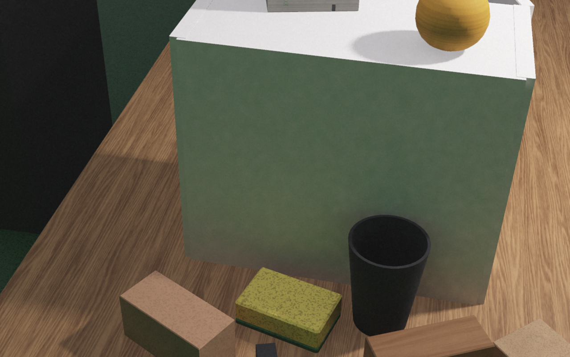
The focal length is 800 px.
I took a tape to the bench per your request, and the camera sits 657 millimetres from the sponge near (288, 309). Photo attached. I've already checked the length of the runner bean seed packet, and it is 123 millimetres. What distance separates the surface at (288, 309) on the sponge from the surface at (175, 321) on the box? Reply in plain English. Straight-line distance, the surface at (288, 309) on the sponge to the surface at (175, 321) on the box: 97 millimetres.
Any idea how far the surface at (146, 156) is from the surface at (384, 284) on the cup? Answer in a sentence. The surface at (384, 284) on the cup and the surface at (146, 156) are 360 millimetres apart.
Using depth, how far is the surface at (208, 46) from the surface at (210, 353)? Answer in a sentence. Going straight from the surface at (208, 46) to the surface at (210, 353) covers 234 millimetres.
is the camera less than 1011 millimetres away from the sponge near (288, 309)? Yes.
